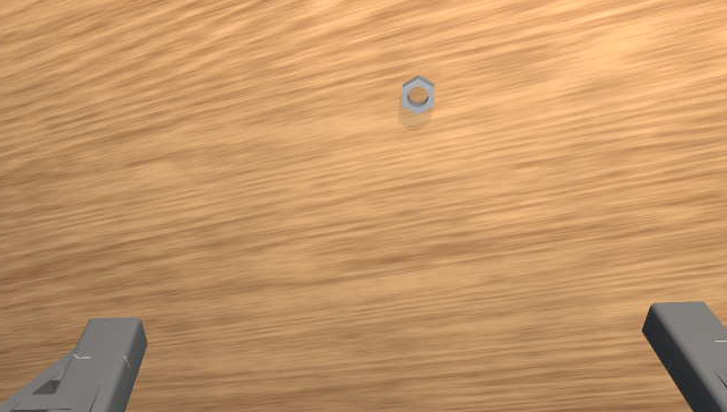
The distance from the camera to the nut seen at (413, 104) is 367 mm.
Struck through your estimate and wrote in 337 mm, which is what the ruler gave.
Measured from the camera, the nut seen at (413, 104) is 337 mm away.
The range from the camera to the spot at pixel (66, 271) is 433 mm.
